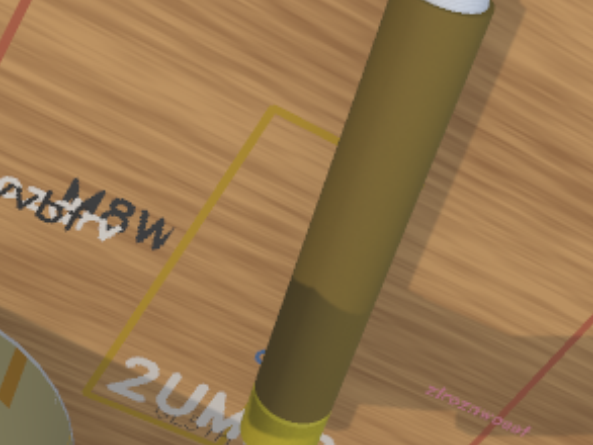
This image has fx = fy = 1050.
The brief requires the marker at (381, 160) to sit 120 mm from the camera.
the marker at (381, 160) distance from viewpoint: 153 mm
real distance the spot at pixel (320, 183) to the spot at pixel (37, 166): 46 mm
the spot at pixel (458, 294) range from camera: 186 mm
